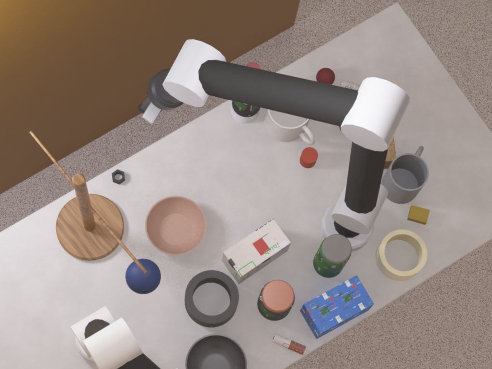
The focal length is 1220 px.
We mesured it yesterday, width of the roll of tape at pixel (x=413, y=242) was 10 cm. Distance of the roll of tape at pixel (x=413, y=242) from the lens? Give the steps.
Real size ≈ 10.0 cm (your figure)
Endpoints: (382, 273), (419, 237)
Apparent size = √((419 - 382)² + (273 - 237)²) = 52 px
Depth = focal length × real size / apparent size = 1220 × 10.0 / 52 = 234.6 cm
